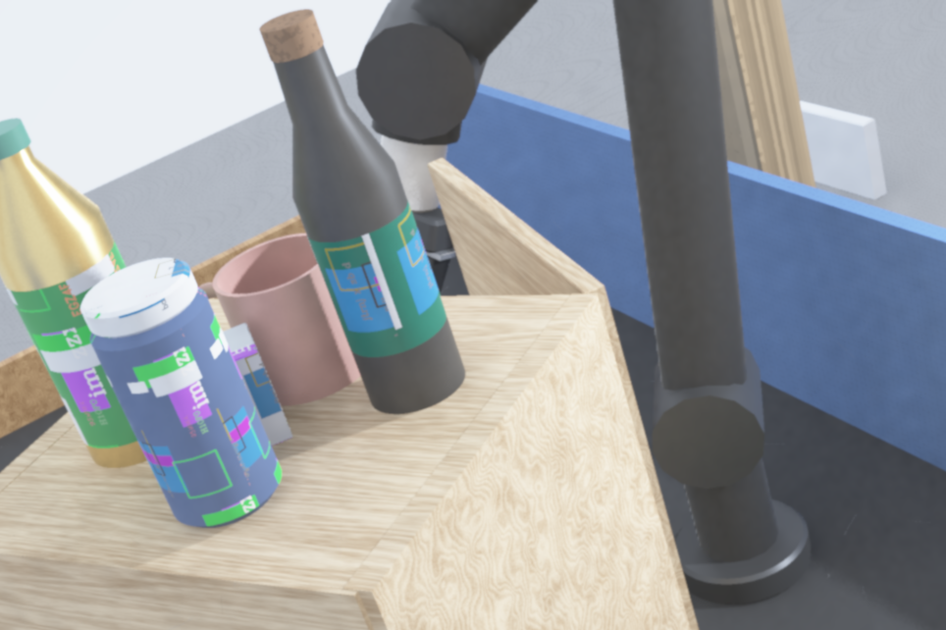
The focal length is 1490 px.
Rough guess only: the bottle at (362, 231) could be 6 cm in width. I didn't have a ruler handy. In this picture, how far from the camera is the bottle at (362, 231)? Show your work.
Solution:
Actual size ≈ 5.8 cm
Endpoints: (305, 229), (404, 192)
Apparent size = sqrt((404 - 305)^2 + (229 - 192)^2) = 106 px
Distance = focal length * actual size / apparent size = 1490 * 5.8 / 106 = 81.5 cm
